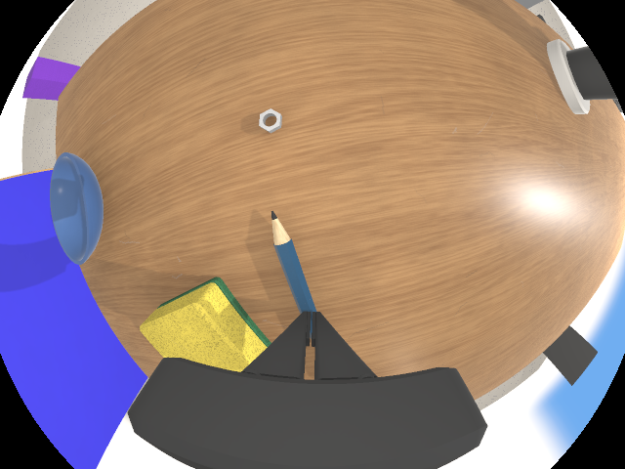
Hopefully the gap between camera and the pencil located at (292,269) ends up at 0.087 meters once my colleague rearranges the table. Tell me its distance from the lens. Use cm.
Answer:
The depth is 9.9 cm.
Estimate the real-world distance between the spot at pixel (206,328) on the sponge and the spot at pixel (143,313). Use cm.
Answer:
Just about 9.8 cm.
